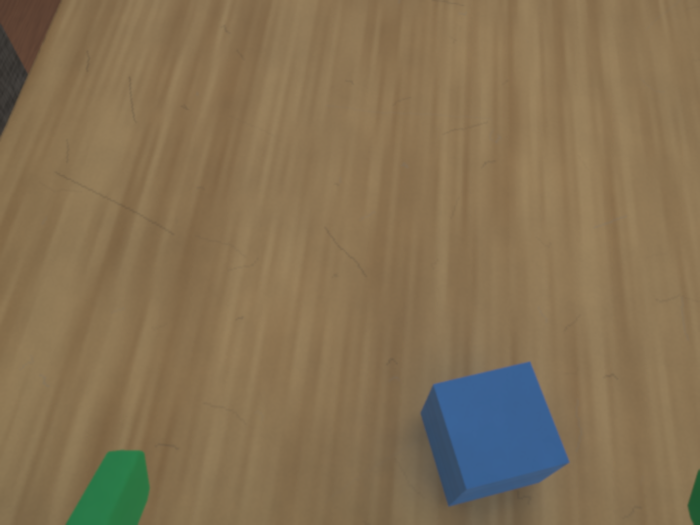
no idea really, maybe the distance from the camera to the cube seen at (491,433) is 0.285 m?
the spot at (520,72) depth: 0.247 m.
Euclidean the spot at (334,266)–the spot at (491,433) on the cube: 0.072 m.
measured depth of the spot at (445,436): 0.162 m.
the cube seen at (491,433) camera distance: 0.159 m.
